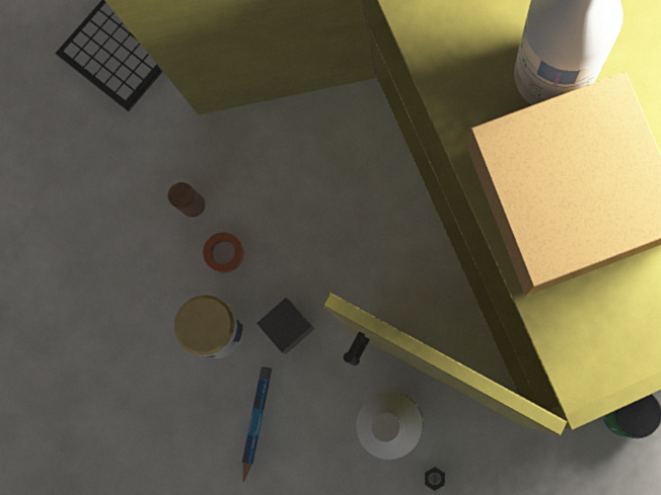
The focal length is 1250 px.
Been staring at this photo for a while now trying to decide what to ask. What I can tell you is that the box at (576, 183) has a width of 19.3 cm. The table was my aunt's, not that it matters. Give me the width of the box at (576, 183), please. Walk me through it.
Actual size = 19.3 cm (your figure)
So the width is 19.3 cm.
